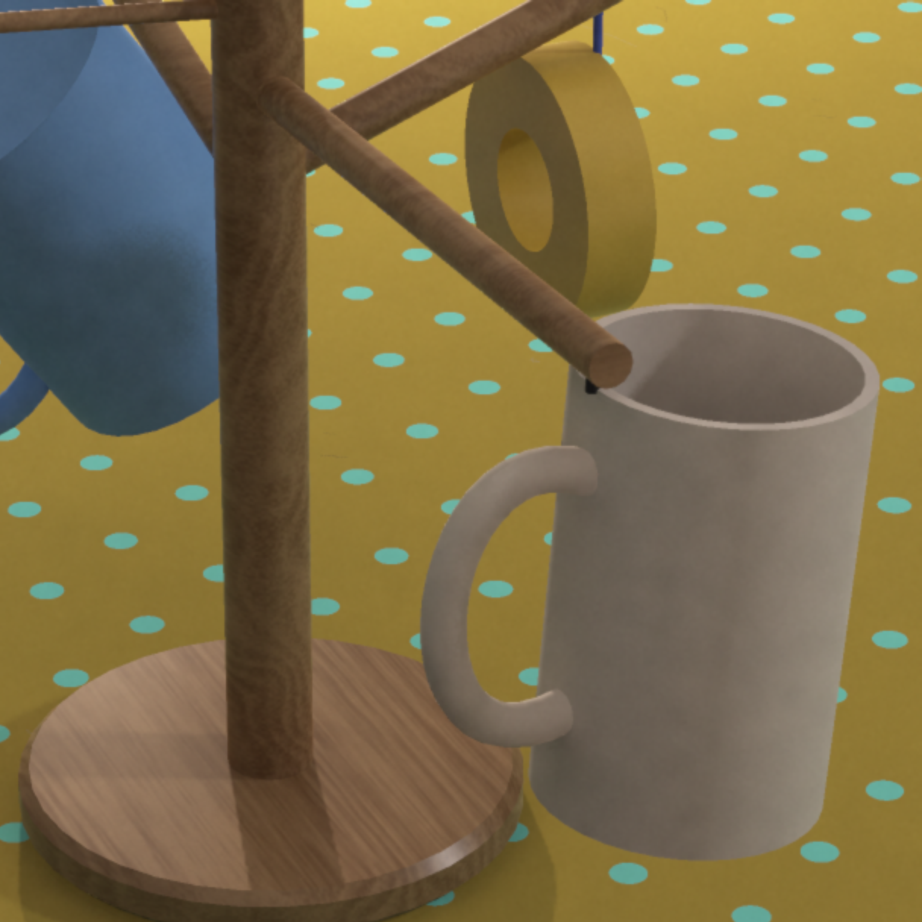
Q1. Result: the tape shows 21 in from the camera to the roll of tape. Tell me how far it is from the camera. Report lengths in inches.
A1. 21

